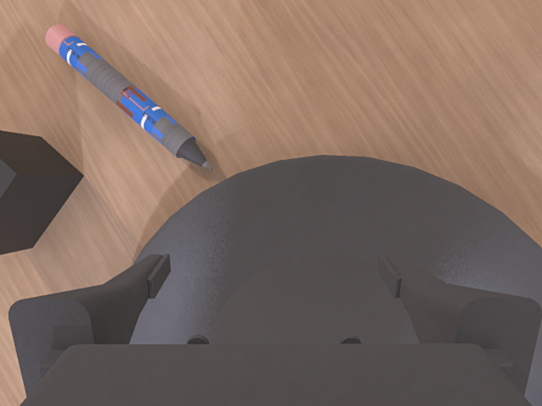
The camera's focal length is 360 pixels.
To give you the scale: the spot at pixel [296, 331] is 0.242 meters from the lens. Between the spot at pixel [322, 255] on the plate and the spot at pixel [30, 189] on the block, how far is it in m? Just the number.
0.19

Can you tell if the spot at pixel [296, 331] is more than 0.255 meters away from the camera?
no

